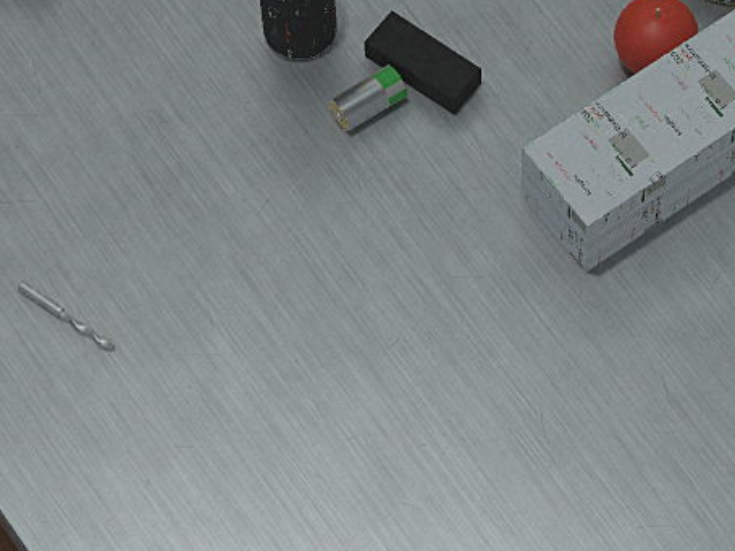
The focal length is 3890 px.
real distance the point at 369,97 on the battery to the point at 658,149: 22 cm.
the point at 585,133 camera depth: 268 cm.
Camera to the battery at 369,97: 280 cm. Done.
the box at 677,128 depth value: 273 cm.
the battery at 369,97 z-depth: 280 cm.
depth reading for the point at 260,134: 282 cm.
